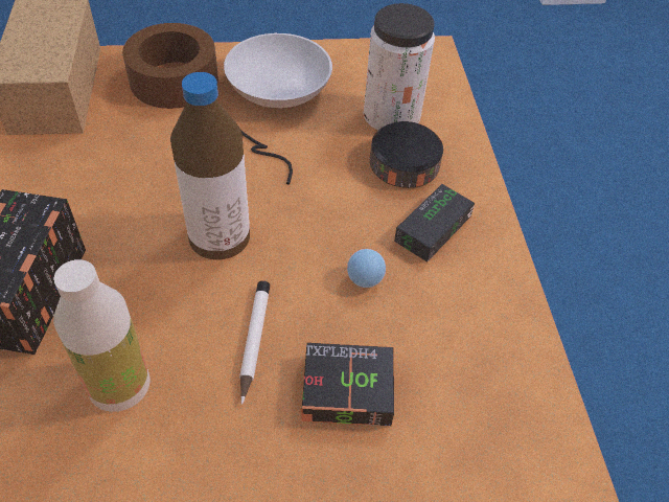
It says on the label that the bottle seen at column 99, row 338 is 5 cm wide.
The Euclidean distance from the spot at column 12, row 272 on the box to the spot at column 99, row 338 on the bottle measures 13 cm.
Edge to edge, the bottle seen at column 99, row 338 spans 5 cm.
